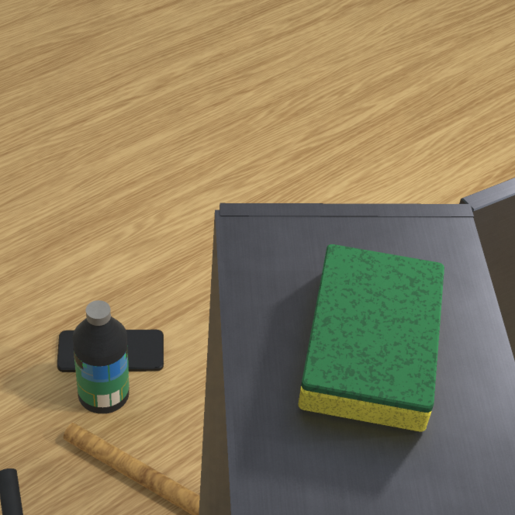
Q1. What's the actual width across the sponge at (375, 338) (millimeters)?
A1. Somewhere near 72 mm.

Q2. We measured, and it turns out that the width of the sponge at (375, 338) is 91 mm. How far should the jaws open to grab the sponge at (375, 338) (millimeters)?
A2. I'll go with the given 91 mm.

